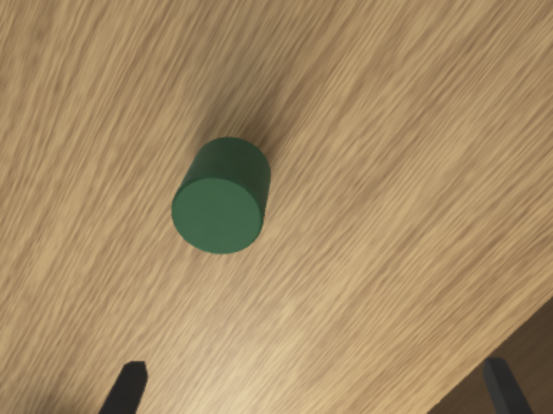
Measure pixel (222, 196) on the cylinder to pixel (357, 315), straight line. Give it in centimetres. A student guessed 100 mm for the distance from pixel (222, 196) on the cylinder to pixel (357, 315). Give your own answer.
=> 12.5 centimetres
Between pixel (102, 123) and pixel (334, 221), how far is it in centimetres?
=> 11.9 centimetres
